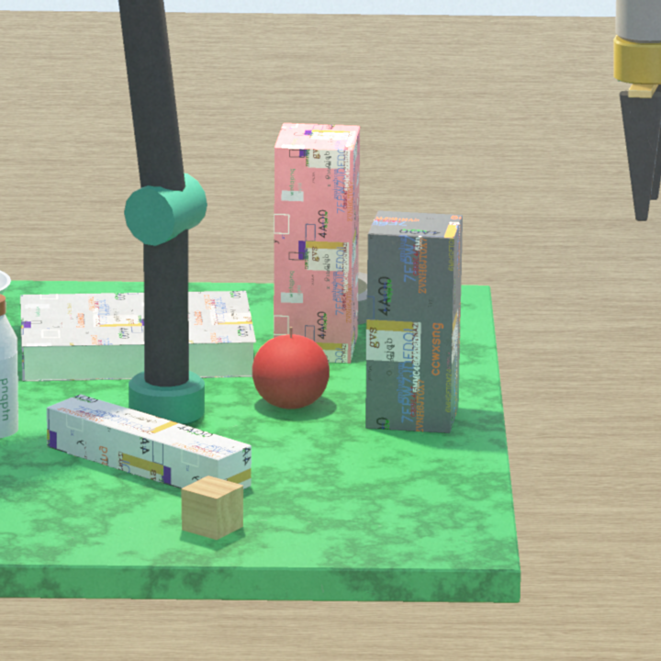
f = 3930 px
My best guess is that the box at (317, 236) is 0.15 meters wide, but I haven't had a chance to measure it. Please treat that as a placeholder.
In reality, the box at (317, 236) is 0.08 meters wide.
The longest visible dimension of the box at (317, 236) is 0.2 meters.
